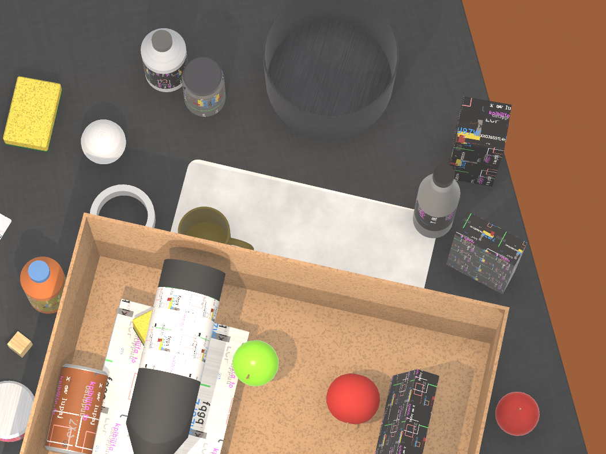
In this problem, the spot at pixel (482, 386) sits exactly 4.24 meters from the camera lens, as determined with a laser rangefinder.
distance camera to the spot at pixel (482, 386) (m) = 4.24
